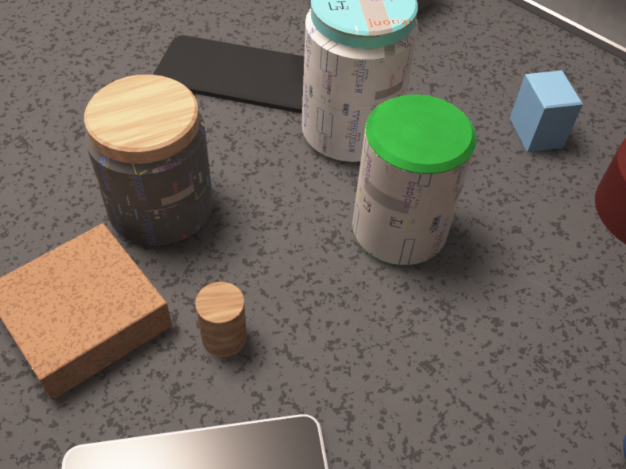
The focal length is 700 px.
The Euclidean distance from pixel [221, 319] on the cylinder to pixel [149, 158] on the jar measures 0.116 m.
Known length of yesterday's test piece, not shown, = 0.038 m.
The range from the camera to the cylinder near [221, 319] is 0.445 m.
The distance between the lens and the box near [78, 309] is 0.462 m.
